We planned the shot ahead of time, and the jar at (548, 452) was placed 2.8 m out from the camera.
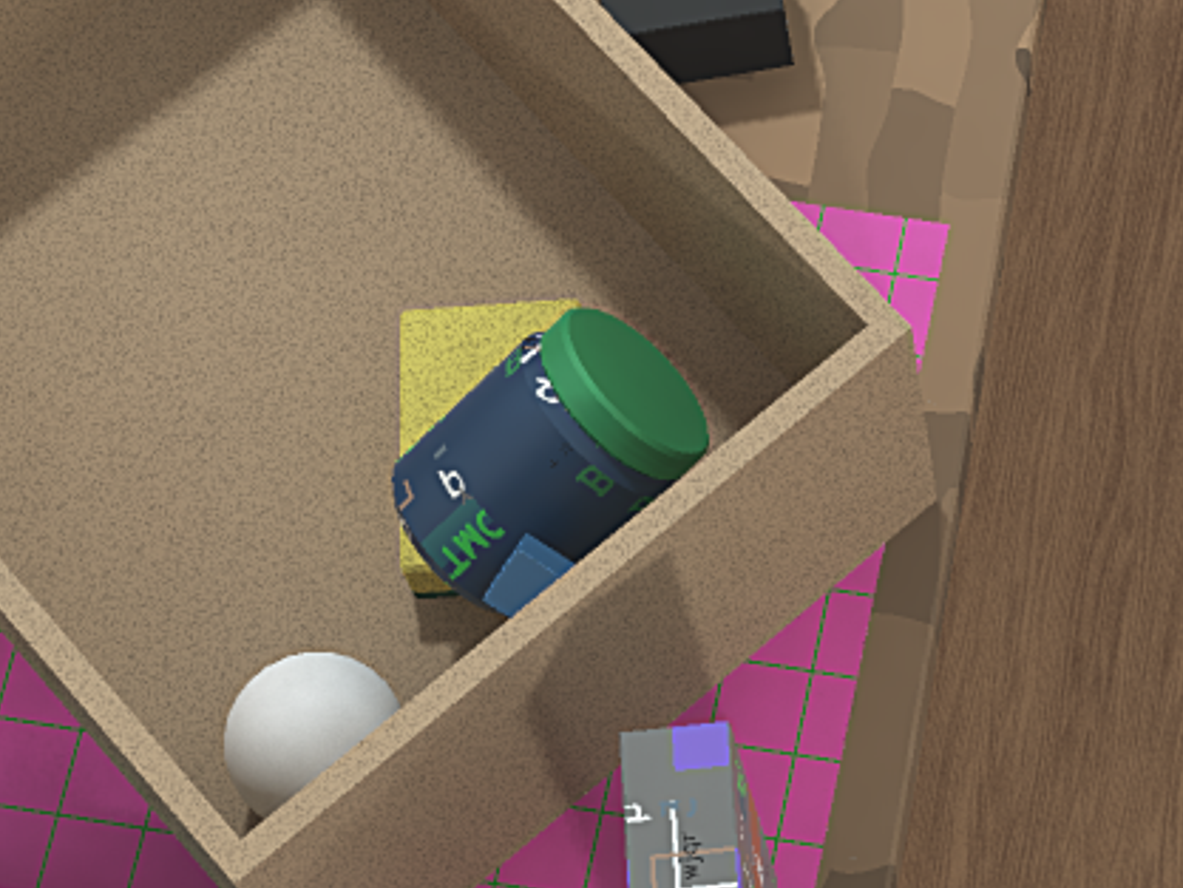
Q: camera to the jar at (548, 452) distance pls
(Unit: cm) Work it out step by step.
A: Depth: about 280.0 cm (as stated)
Answer: 280.0 cm
